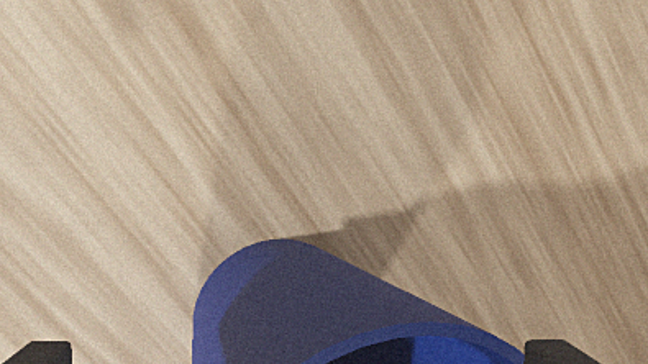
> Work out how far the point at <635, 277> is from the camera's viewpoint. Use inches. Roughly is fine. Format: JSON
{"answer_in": 11}
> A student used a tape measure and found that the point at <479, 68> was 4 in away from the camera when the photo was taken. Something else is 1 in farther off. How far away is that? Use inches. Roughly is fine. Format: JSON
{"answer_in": 5}
